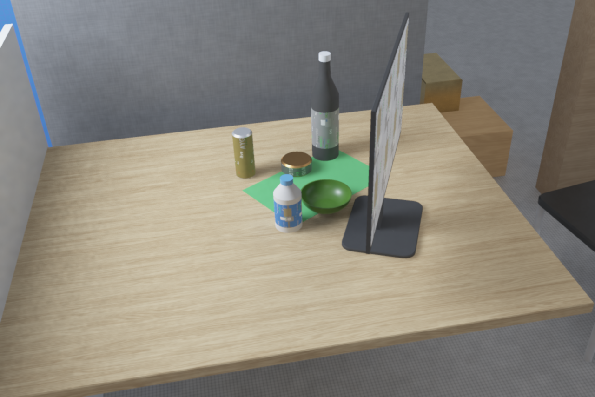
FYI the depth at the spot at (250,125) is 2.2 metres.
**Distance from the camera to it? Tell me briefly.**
2.2 metres from the camera.

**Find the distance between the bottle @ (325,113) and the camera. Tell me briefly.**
Depth: 1.9 metres.

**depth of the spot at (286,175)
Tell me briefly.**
1.66 metres.

